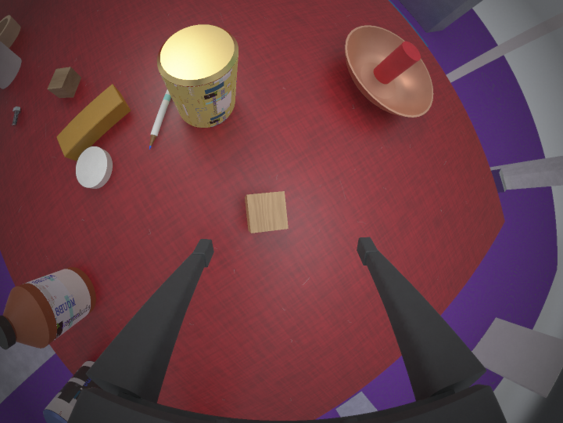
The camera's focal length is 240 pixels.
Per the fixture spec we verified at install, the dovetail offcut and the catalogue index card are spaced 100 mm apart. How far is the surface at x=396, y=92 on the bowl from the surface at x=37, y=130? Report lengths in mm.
Going straight from the surface at x=396, y=92 on the bowl to the surface at x=37, y=130 covers 586 mm.

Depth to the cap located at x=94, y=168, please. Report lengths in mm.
Along the camera's viewing axis, the cap located at x=94, y=168 is 224 mm out.

